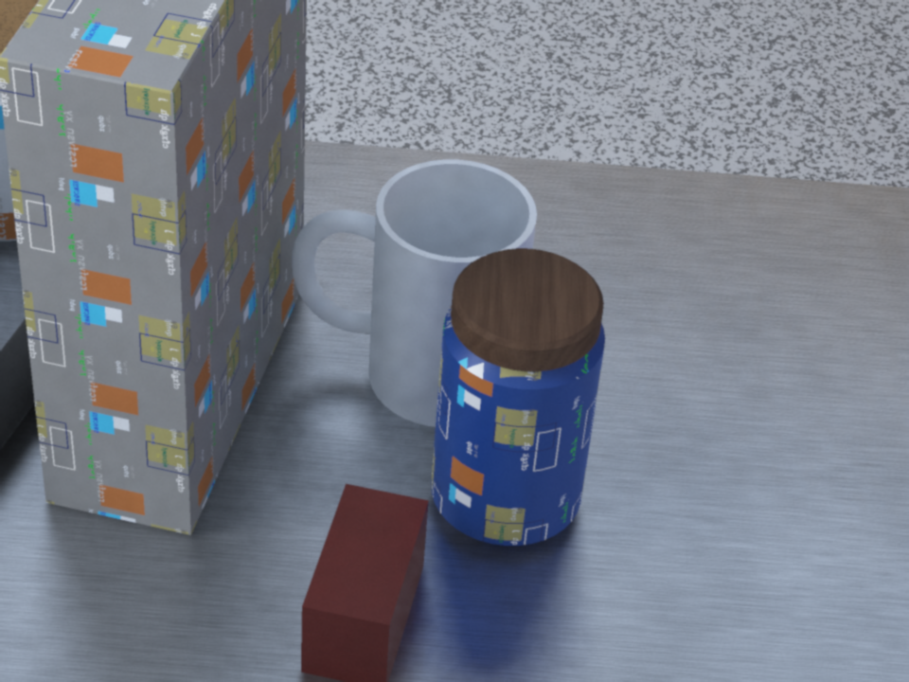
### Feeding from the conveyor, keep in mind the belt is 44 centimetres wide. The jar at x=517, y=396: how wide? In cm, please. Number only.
6.2

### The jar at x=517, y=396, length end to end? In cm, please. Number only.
12.4

